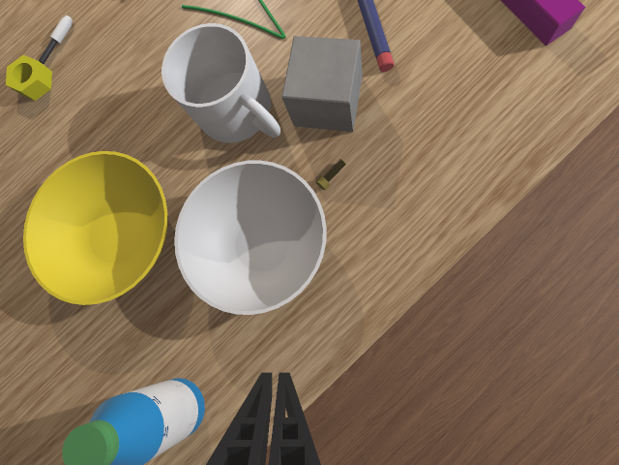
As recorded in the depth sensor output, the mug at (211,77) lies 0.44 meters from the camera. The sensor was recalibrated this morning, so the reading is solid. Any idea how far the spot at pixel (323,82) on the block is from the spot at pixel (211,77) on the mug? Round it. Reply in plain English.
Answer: 0.14 meters
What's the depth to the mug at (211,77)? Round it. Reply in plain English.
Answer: You said it's 0.44 meters.
